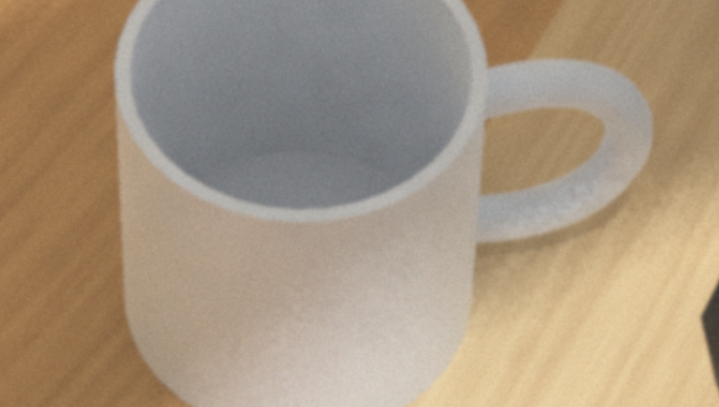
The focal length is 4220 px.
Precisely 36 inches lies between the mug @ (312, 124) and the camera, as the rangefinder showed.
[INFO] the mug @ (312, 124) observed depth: 36 inches
